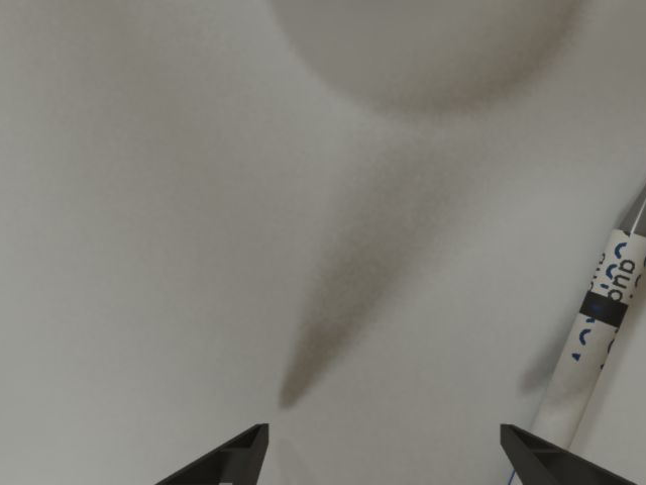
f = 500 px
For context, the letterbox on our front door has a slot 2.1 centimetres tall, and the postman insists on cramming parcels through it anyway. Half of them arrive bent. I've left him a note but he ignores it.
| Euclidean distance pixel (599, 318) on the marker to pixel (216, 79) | 13 centimetres. |
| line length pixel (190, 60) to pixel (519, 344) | 13 centimetres. |
